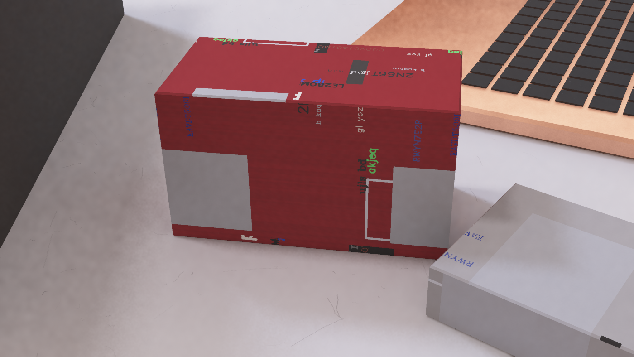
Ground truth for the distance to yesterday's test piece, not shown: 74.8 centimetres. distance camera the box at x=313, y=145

33.2 centimetres

